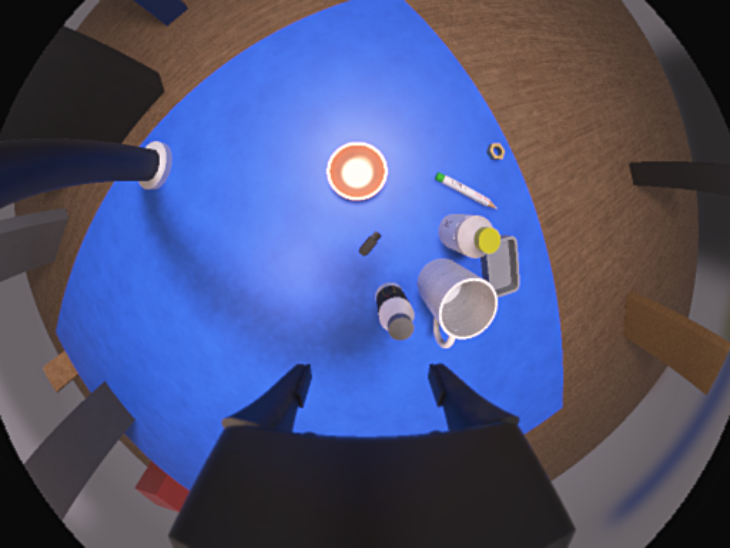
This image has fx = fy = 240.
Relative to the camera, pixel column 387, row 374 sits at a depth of 16.5 inches.
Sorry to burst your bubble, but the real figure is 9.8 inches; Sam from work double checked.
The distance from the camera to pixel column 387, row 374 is 9.8 inches.
